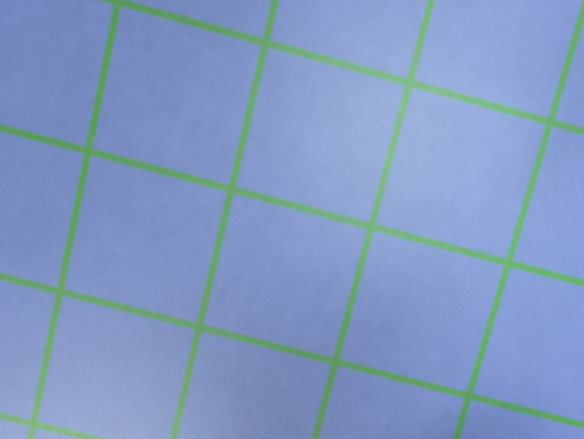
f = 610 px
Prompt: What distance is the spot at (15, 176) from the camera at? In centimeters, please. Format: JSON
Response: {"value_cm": 26.3}

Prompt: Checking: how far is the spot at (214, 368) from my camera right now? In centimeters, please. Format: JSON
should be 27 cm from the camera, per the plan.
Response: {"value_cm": 25.6}

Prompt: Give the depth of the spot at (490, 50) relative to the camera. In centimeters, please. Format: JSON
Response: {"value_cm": 24.2}

